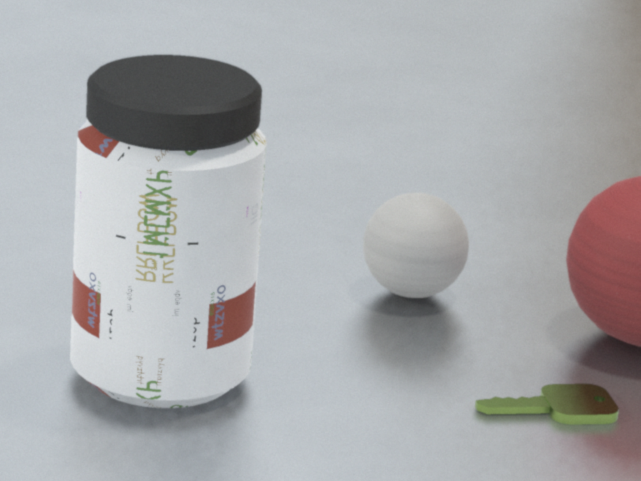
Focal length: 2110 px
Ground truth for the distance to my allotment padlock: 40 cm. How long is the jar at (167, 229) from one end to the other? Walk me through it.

Depth ≈ 70.8 cm
Edges: (163, 407), (174, 55)
Size in pixels = √((174 − 163)² + (407 − 55)²) = 352 px
True size = depth × size in pixels ÷ focal length = 70.8 × 352 ÷ 2110 = 11.8 cm
